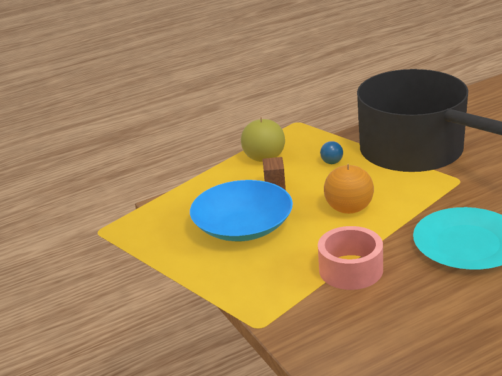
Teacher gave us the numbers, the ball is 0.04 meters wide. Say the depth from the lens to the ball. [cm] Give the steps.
Physical size = 4.0 cm (from the question)
Edge pixels: (320, 152), (342, 152)
Apparent size = 342 − 320 = 22 px
Focal length ≈ 830 px
Depth = focal length × physical size ÷ apparent size = 830 × 4.0 ÷ 22 = 150.9 cm
